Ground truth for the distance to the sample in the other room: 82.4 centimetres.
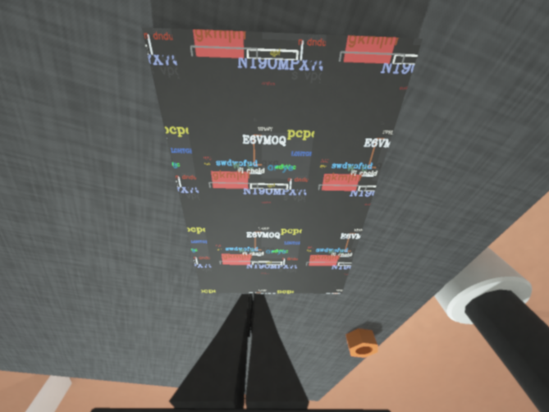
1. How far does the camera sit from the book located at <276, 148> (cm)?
About 16.5 centimetres
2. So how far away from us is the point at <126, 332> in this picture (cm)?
About 32.3 centimetres
